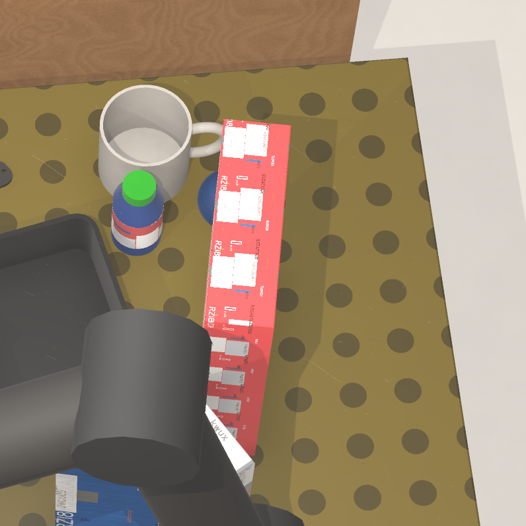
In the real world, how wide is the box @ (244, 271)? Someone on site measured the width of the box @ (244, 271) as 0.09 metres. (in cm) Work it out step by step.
Actual size ~ 9.0 cm (from the question)
No estimate is needed, so the answer is 9.0 cm.
